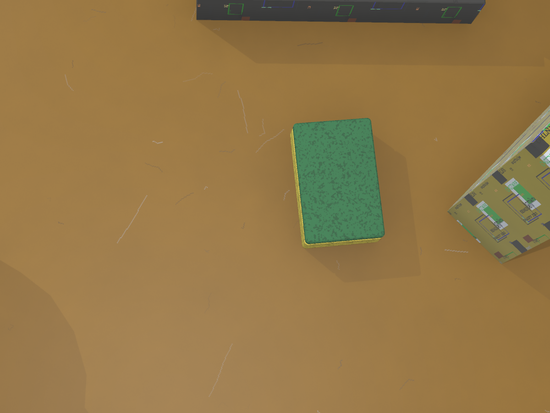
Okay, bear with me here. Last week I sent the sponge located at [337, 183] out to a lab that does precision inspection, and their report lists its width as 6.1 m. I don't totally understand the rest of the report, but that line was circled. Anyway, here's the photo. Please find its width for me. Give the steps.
6.1 m can't be right, so I'll go by the picture.
Depth ~ 82.5 cm
Edge pixels: (295, 187), (377, 178)
Size in the image = sqrt((377 - 295)**2 + (187 - 178)**2) = 82 px
Focal length ~ 1120 px
Physical size = depth * size in the image / focal length = 82.5 * 82 / 1120 = 6.0 cm
